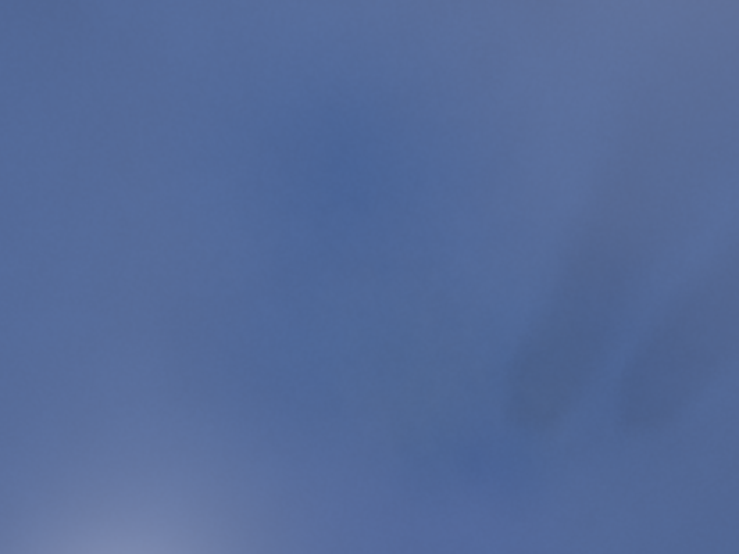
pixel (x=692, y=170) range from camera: 137 mm.
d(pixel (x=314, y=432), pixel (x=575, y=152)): 66 mm.
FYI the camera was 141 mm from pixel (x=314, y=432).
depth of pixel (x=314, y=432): 141 mm.
